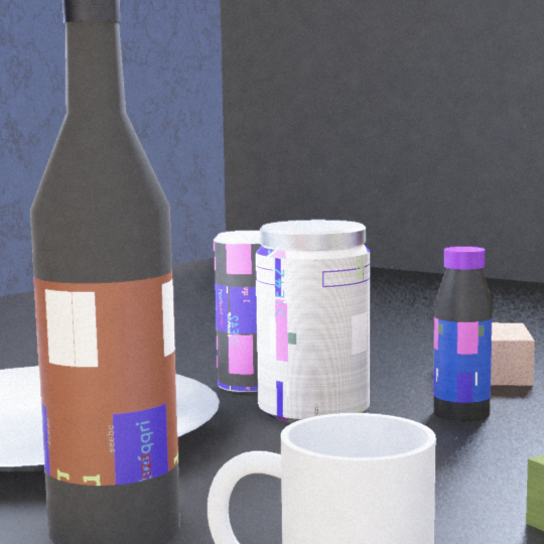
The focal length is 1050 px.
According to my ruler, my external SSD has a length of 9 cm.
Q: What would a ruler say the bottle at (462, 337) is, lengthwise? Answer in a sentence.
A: The span of the bottle at (462, 337) along its longest direction is 13.2 cm.
